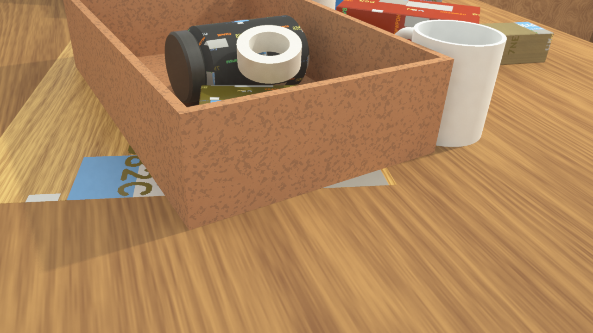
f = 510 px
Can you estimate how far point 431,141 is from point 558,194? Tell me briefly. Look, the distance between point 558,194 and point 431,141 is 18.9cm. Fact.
From what you told me, 18.9cm.
